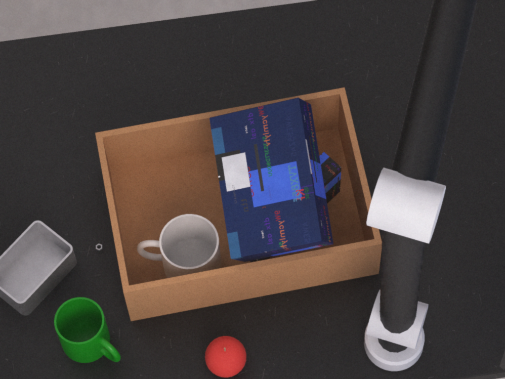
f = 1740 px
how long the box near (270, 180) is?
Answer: About 0.7 ft, I think.
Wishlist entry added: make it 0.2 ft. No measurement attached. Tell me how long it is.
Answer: Approximately 0.7 ft.
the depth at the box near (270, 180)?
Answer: Close to 8.2 ft.
